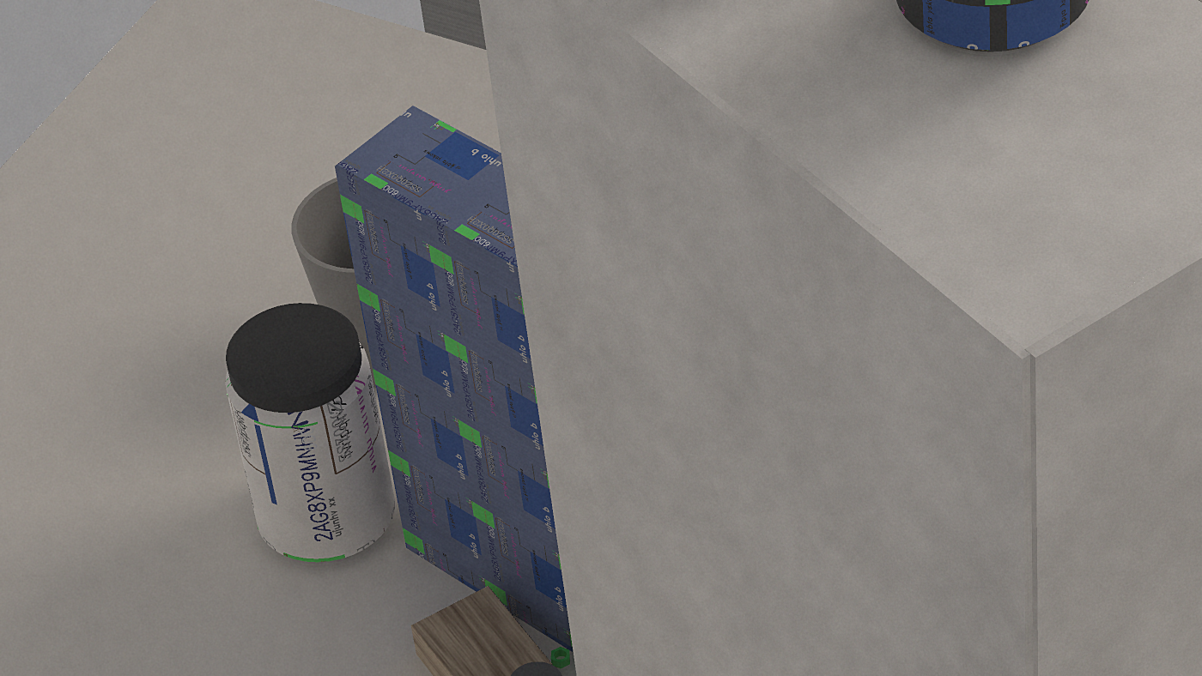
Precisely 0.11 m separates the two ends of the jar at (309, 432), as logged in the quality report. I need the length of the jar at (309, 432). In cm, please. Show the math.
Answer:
Physical size ≈ 11.0 cm (given)
Answer: 11.0 cm
